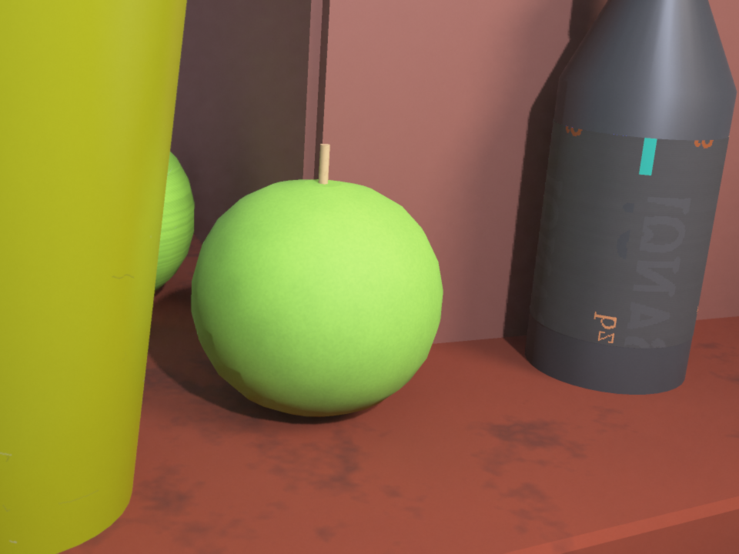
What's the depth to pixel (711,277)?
35 centimetres.
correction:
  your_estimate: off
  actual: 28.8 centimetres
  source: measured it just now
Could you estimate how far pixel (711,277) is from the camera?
28.8 centimetres.
